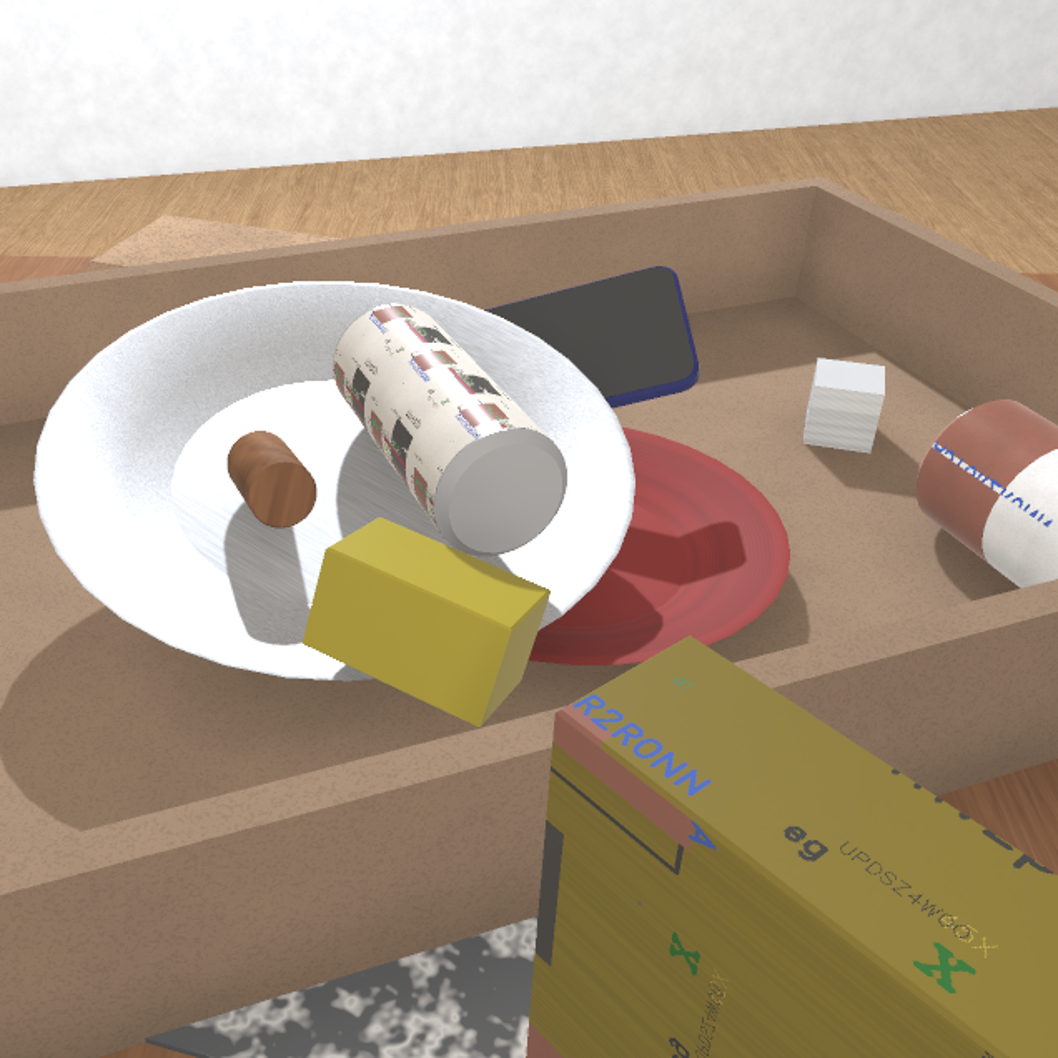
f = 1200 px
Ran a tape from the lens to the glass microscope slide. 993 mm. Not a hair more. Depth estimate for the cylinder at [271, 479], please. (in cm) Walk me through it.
True span ≈ 2.6 cm
Edge pixels: (243, 498), (298, 461)
Apparent span = √((298 - 243)² + (498 - 461)²) = 66 px
Distance from the camera = focal length × true span / apparent span = 1200 × 2.6 / 66 = 47.3 cm
